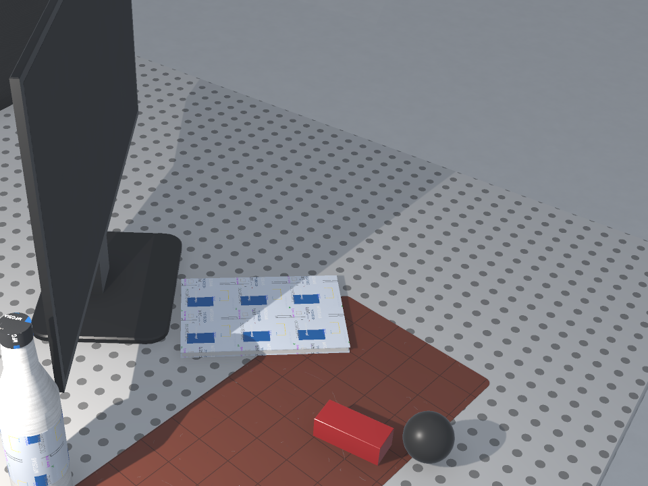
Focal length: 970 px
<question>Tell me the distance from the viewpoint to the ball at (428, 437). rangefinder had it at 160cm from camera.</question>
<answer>160cm</answer>
